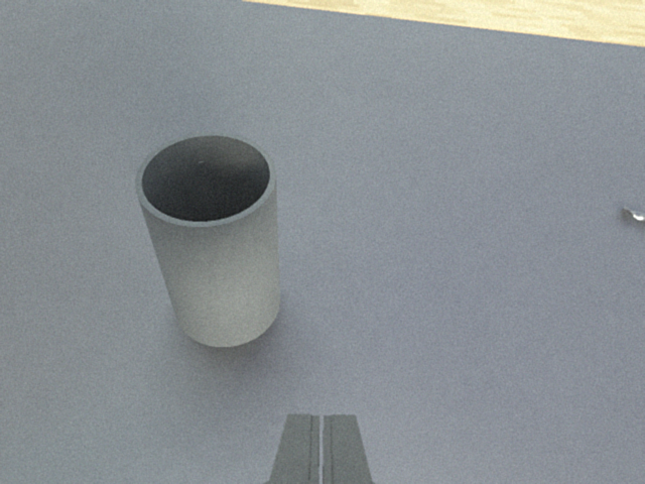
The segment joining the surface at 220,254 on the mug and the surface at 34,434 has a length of 14.1cm.
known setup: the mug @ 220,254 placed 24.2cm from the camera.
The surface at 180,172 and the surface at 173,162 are 0.9cm apart.
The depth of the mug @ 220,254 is 24.2cm.
